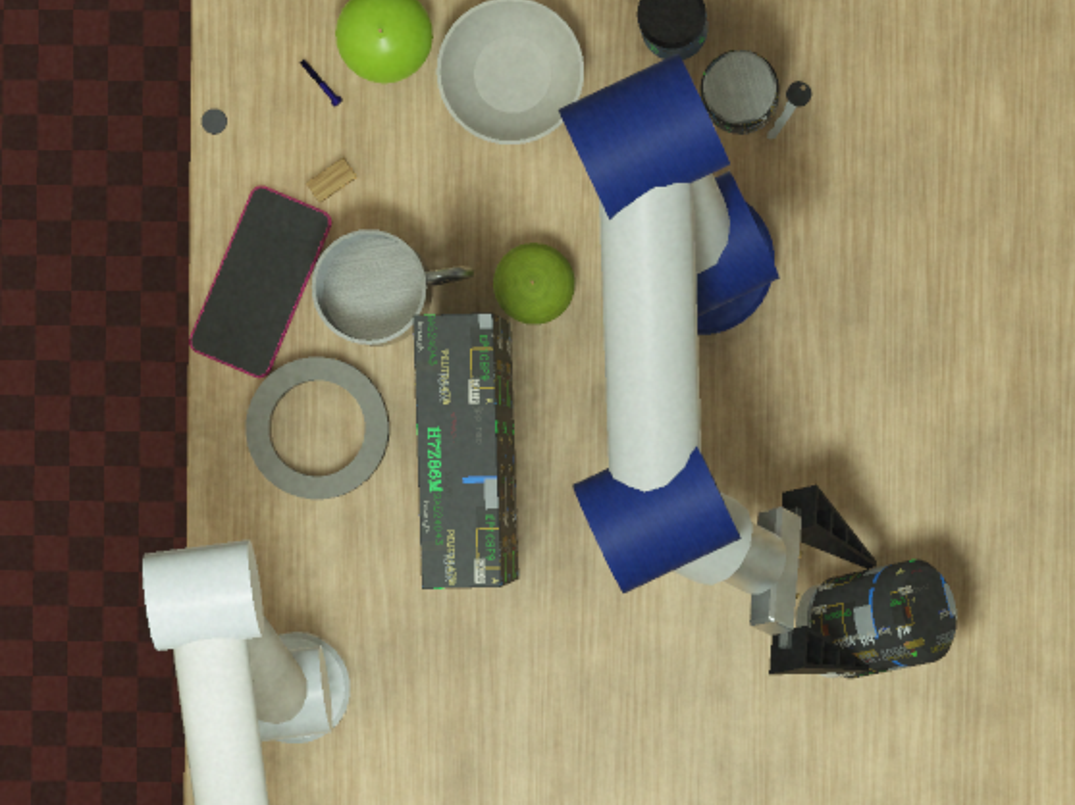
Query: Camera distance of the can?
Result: 13.6ft
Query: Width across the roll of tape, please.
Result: 0.4ft
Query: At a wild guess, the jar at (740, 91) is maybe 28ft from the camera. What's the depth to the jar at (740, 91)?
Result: 13.7ft
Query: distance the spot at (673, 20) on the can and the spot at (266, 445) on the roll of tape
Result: 1.5ft
